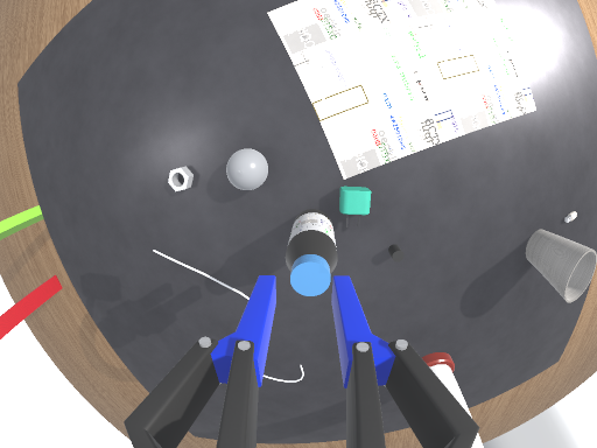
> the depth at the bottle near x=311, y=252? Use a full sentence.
The bottle near x=311, y=252 sits 0.196 m from the camera.
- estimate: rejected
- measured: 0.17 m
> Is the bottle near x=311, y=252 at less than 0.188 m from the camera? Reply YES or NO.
YES
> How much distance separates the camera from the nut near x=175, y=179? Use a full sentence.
The nut near x=175, y=179 sits 0.241 m from the camera.
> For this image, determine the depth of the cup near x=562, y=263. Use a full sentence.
Relative to the camera, the cup near x=562, y=263 sits at a depth of 0.17 m.
